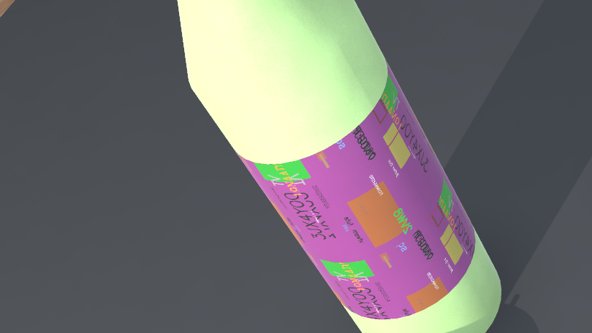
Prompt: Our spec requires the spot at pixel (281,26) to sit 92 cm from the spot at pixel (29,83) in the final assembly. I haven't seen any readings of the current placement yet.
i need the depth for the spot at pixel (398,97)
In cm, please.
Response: The spot at pixel (398,97) sits about 41.1 cm away.

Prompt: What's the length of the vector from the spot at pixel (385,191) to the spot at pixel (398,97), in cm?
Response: That's roughly 4 cm.

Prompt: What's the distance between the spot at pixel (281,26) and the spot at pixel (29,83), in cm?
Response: 60.3 cm

